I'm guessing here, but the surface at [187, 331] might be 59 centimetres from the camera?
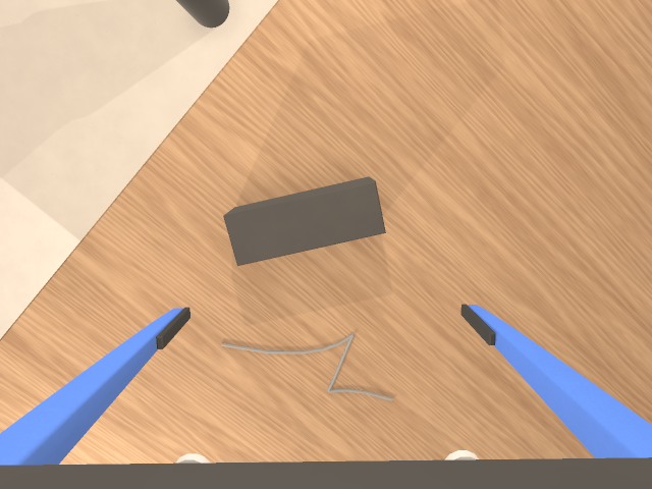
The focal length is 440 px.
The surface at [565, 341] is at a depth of 51 centimetres.
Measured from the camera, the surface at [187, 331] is 50 centimetres away.
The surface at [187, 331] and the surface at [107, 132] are 78 centimetres apart.
